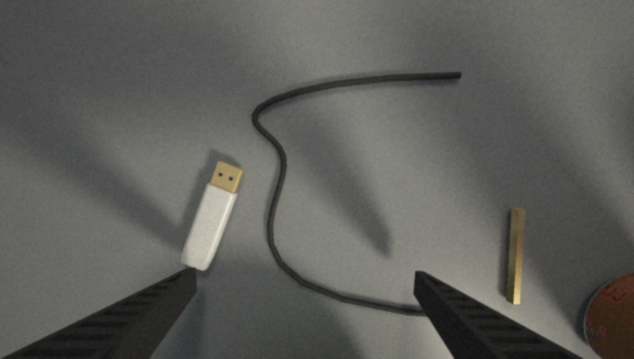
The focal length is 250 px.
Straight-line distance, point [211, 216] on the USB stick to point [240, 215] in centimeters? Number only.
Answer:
1.4
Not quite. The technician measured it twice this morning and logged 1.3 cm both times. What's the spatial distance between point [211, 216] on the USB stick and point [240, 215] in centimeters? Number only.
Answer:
1.3
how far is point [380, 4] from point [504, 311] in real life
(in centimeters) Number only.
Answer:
16.2
